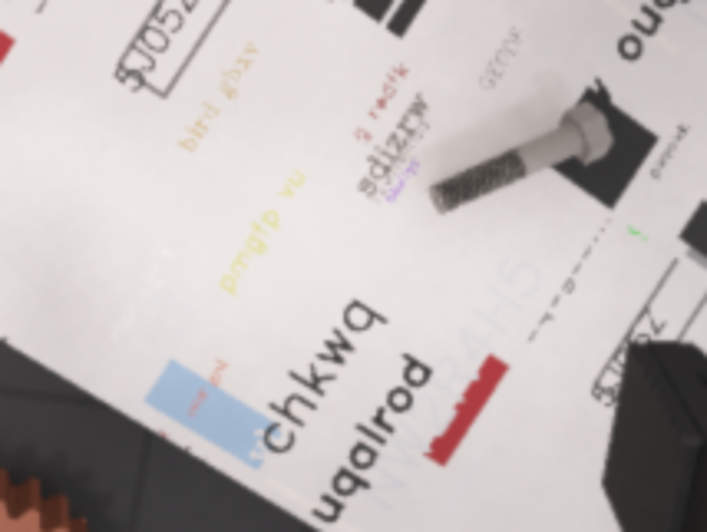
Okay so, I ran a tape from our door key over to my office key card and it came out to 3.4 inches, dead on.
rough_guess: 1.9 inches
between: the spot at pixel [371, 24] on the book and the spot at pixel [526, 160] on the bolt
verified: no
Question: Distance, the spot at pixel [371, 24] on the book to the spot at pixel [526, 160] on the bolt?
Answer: 1.5 inches

